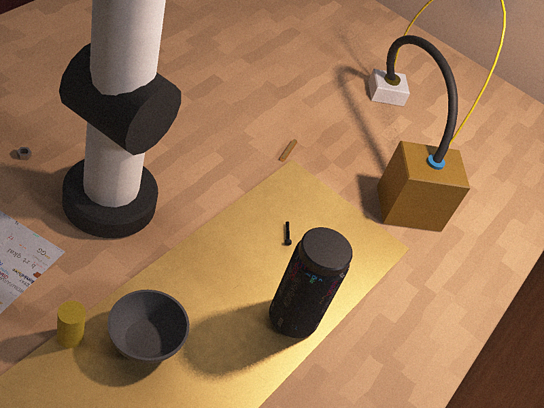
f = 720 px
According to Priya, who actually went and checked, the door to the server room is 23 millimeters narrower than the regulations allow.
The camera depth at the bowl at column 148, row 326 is 825 millimeters.
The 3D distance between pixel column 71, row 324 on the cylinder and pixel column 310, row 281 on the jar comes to 257 millimeters.
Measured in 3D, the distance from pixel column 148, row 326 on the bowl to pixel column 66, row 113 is 365 millimeters.
